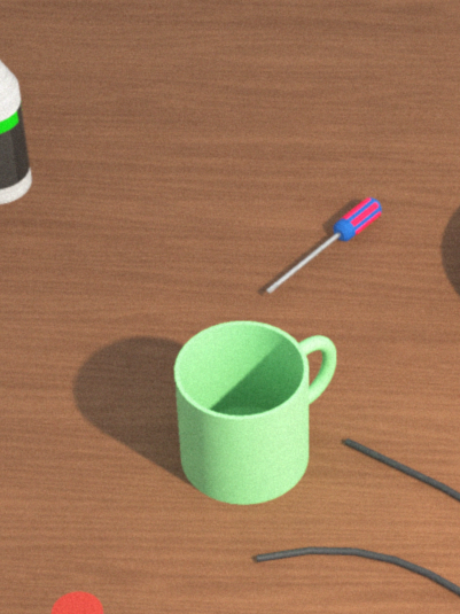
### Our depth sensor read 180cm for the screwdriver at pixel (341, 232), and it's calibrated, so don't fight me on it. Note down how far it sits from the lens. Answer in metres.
1.8 metres

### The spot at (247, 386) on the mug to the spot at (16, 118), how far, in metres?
0.36 metres

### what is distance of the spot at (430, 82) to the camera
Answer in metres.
1.97 metres

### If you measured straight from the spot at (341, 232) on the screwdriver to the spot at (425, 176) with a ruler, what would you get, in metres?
0.13 metres

